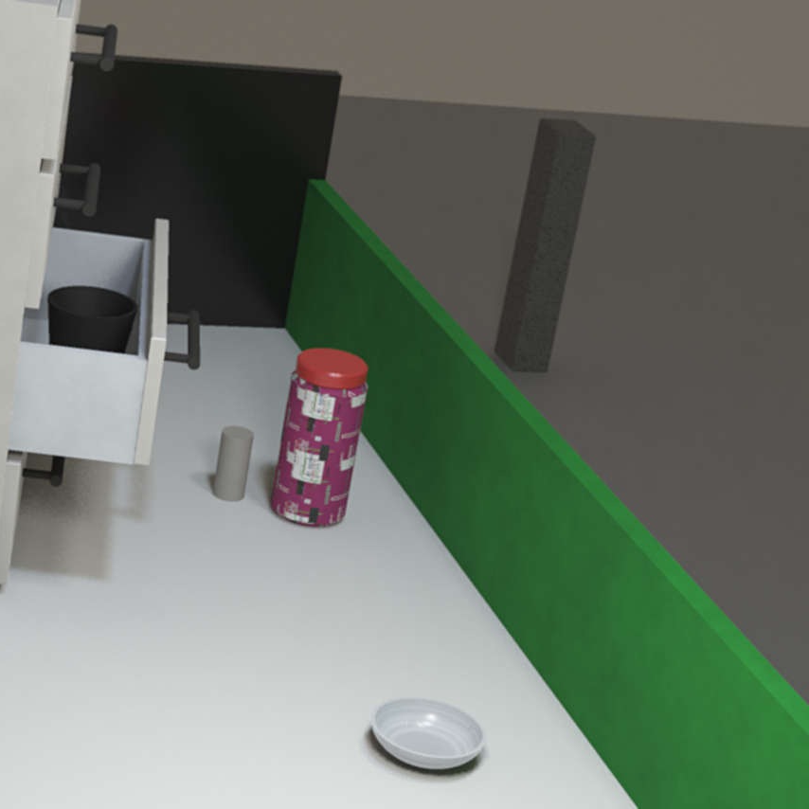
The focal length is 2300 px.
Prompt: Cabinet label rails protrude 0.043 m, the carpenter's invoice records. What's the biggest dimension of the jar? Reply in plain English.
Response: Maybe 0.16 m.

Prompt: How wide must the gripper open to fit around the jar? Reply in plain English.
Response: 0.07 m or so.

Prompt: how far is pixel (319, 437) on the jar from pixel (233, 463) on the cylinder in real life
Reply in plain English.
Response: Straight line: 0.1 m.

